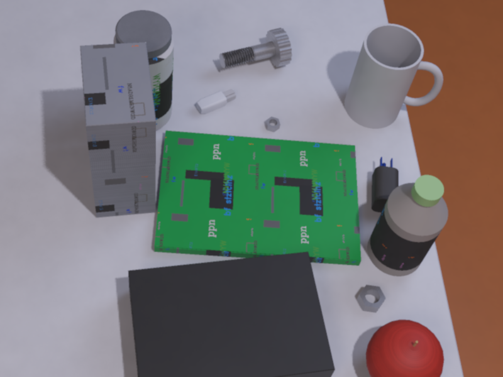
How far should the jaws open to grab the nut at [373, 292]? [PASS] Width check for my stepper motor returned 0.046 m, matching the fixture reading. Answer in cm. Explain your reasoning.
Distance from the camera ≈ 88.9 cm
Edges: (360, 291), (380, 305)
Size in the image = √((380 - 360)² + (305 - 291)²) = 24 px
Focal length ≈ 820 px
Physical size = distance from the camera × size in the image / focal length = 88.9 × 24 / 820 = 2.6 cm
